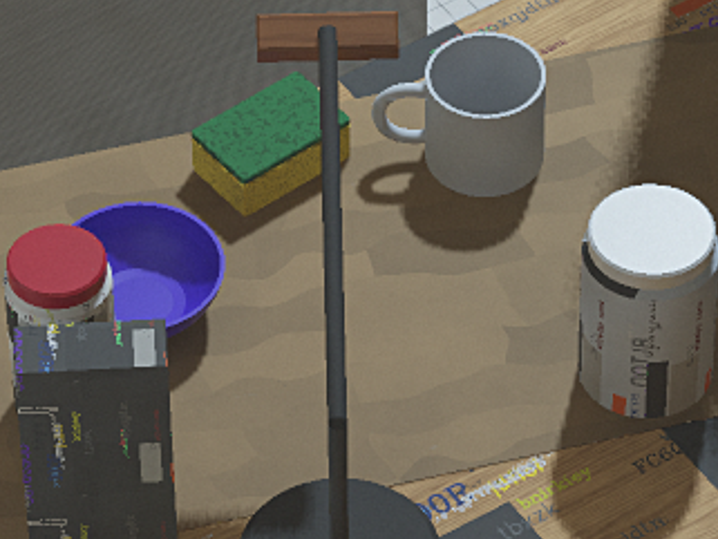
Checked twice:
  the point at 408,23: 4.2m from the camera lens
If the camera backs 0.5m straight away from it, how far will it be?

4.7m.

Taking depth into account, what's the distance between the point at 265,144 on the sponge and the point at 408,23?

0.69m.

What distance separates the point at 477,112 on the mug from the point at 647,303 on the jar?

0.33m.

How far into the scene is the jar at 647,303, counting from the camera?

3.31m.

